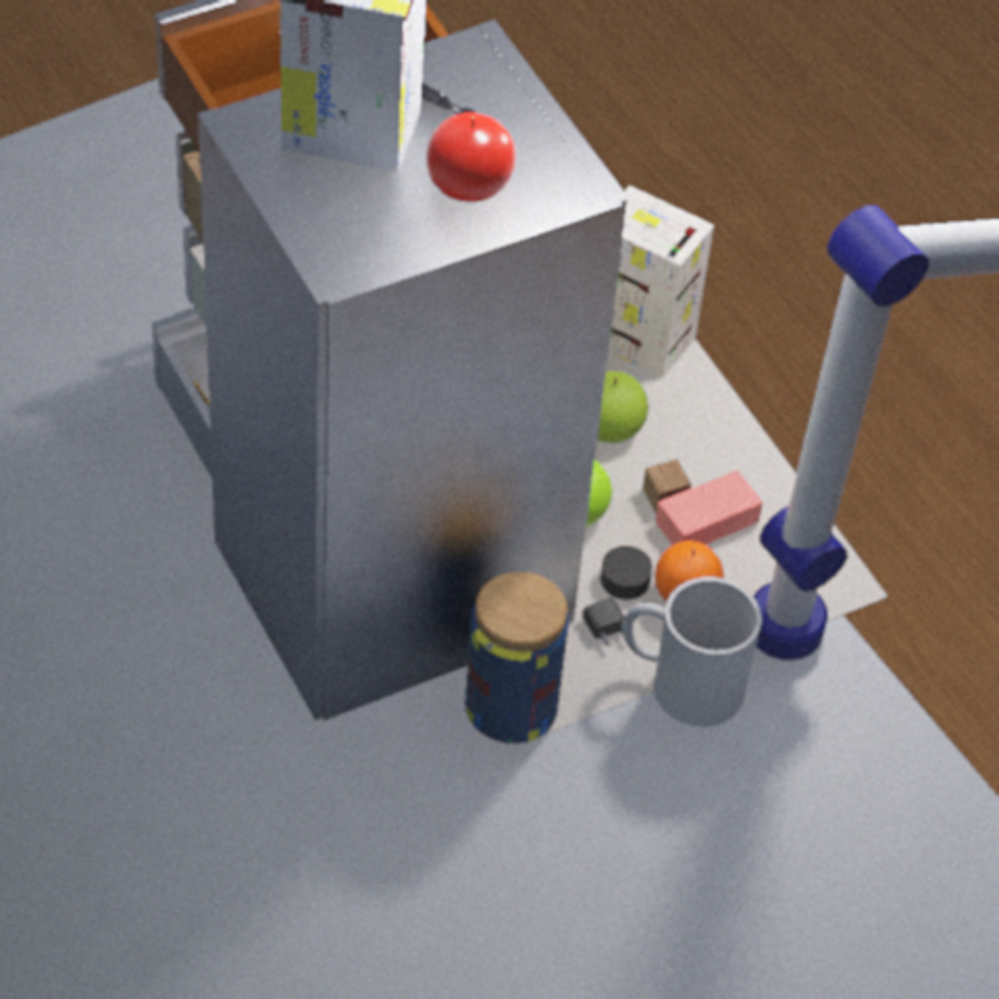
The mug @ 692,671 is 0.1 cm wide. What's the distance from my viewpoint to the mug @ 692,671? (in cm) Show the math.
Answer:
0.1 cm can't be right, so I'll go by the picture.
True size ≈ 9.8 cm
Edge pixels: (655, 674), (758, 628)
Size in the image = √((758 - 655)² + (674 - 628)²) = 113 px
Focal length ≈ 2850 px
Depth = focal length · true size / size in the image = 2850 · 9.8 / 113 = 247.2 cm
